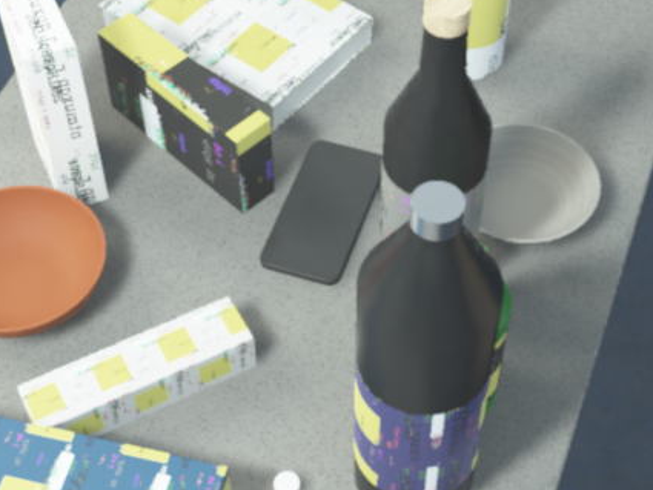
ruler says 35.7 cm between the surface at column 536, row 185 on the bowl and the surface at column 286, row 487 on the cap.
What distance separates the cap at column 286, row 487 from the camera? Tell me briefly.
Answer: The depth is 96.4 cm.
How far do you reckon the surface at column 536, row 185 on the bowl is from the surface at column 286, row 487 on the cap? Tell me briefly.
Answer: According to the information above, 35.7 cm.
